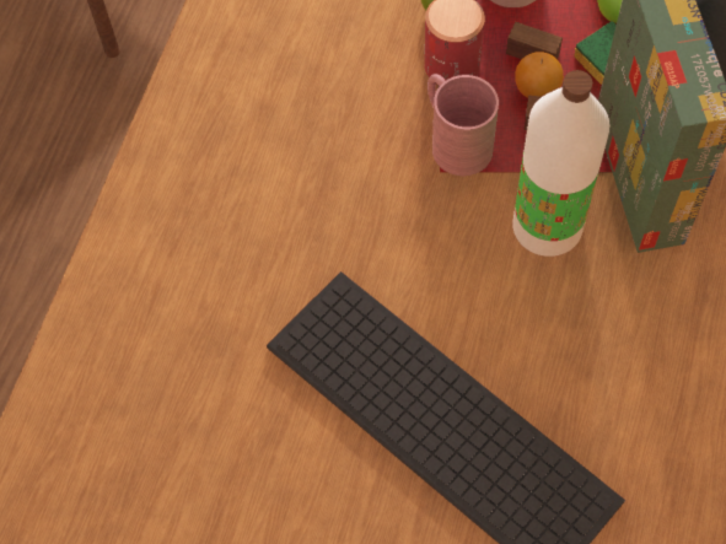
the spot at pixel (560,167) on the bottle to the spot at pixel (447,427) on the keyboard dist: 0.32m
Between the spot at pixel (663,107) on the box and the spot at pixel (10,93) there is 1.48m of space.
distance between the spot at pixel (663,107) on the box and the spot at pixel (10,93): 1.48m
